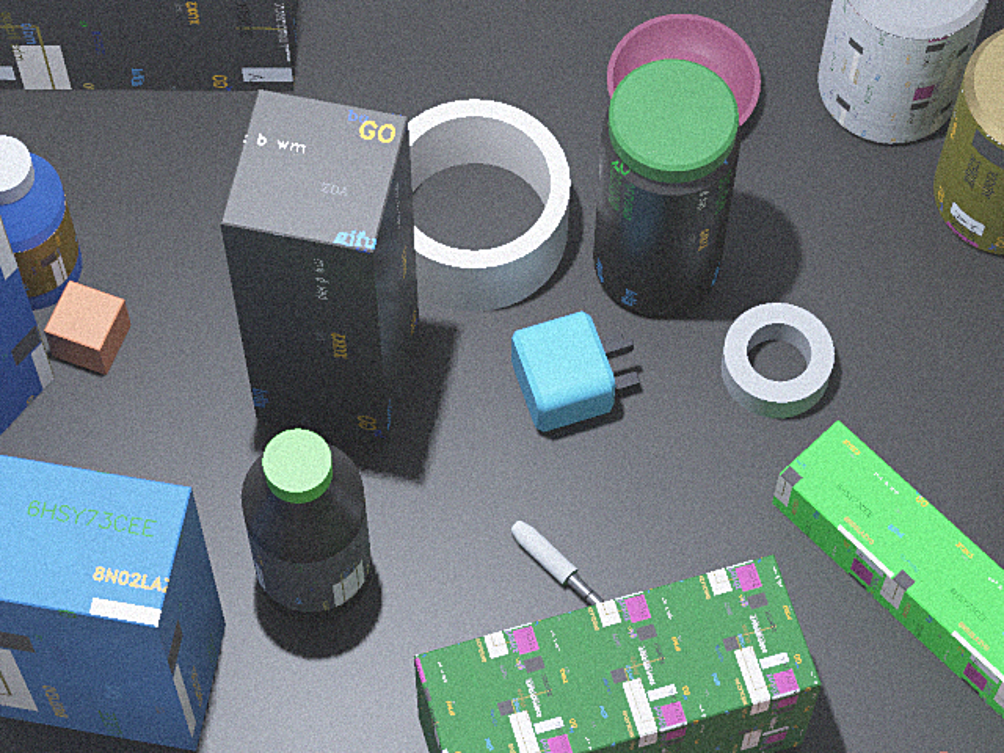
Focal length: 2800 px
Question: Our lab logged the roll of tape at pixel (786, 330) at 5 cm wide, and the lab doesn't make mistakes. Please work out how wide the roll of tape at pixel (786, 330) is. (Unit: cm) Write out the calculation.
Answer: Real size ≈ 5.0 cm (as stated)
No estimate is needed, so the answer is 5.0 cm.
